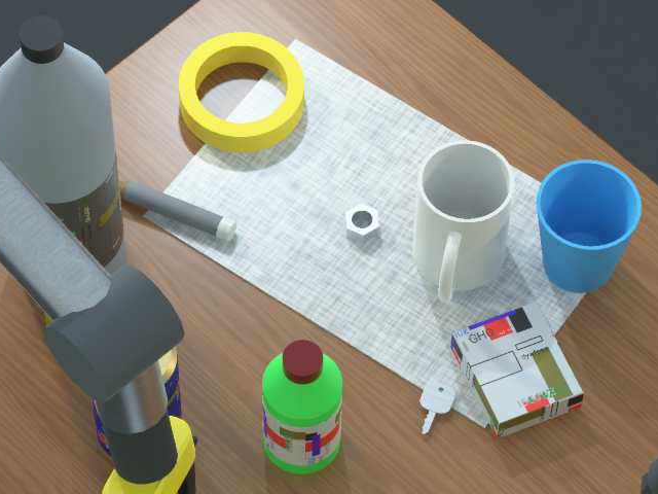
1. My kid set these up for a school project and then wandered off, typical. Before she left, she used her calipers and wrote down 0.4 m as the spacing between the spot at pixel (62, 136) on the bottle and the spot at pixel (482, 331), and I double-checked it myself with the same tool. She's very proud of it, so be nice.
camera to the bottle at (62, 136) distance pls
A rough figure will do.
2.1 m
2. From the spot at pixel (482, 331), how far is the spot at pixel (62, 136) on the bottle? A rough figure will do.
0.4 m
